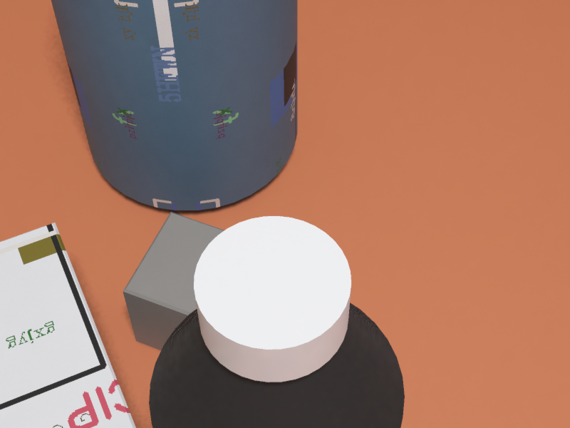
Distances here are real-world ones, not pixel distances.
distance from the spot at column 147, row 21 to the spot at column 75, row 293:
9 cm.
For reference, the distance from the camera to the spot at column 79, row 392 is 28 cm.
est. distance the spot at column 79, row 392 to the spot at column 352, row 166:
16 cm.
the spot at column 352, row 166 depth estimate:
40 cm.
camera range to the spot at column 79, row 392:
28 cm.
